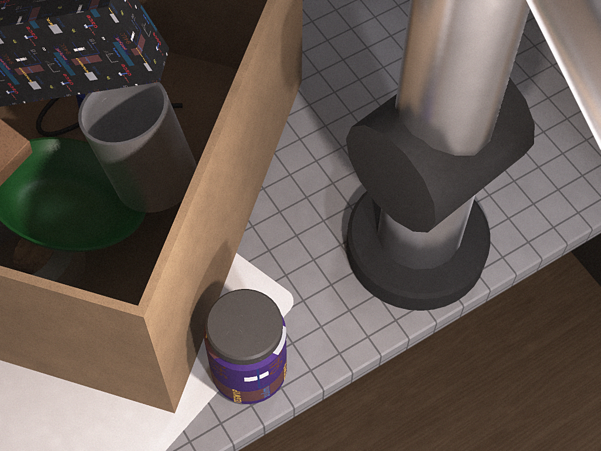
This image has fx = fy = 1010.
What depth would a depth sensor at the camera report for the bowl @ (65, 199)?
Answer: 98.5 cm.
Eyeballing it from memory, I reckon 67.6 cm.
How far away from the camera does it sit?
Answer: 98.5 cm.
